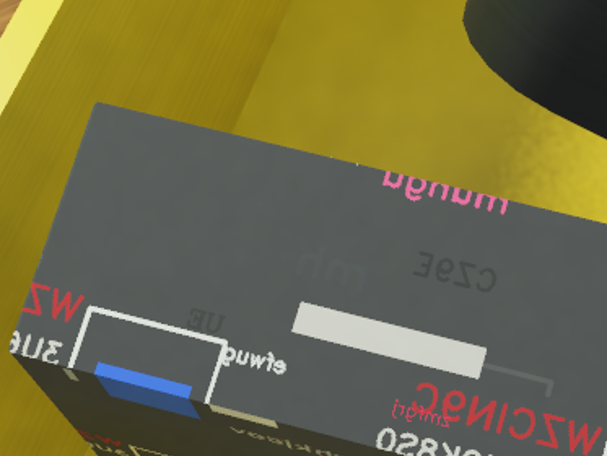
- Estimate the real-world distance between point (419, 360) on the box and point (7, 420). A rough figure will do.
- About 18 cm.
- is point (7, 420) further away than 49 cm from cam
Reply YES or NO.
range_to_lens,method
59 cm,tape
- YES.
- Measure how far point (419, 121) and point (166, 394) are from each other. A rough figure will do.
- About 32 cm.
